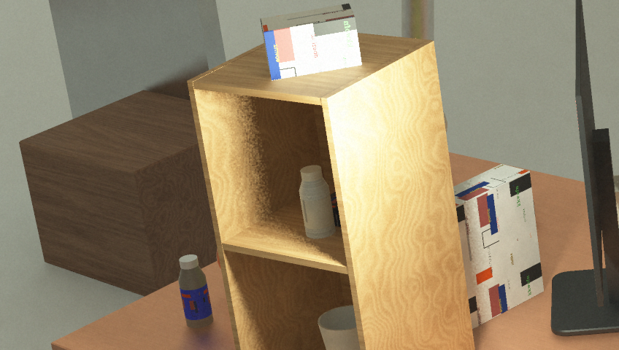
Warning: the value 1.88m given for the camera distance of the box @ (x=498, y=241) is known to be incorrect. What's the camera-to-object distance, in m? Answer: 3.11
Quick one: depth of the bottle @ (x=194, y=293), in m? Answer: 3.25
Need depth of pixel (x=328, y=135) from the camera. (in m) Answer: 2.69
